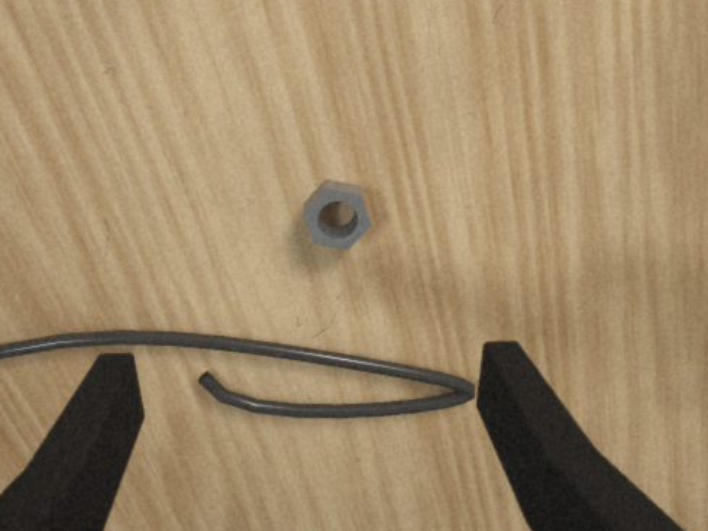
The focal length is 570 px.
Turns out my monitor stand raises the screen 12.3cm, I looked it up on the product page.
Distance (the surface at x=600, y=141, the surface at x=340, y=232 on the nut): 8.8cm
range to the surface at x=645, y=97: 18.3cm
